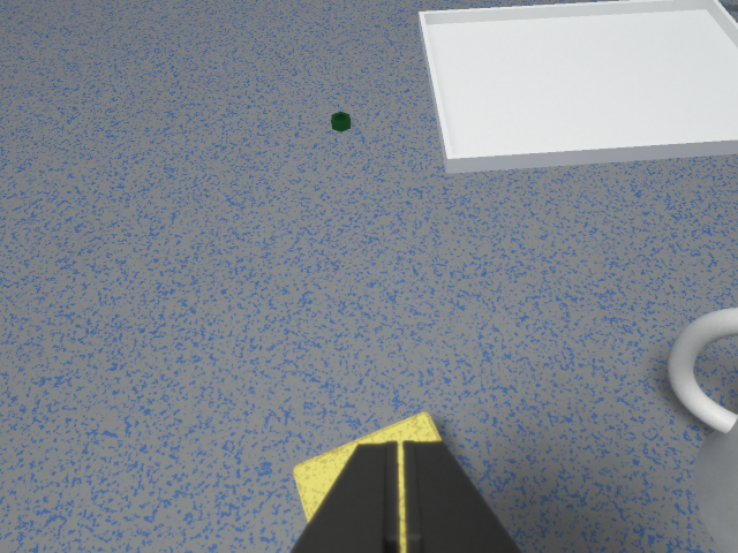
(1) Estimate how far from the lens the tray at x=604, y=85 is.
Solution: 380 millimeters
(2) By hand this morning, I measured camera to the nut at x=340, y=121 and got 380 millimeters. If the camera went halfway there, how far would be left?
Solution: 190 millimeters
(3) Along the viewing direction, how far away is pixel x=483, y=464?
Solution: 233 millimeters
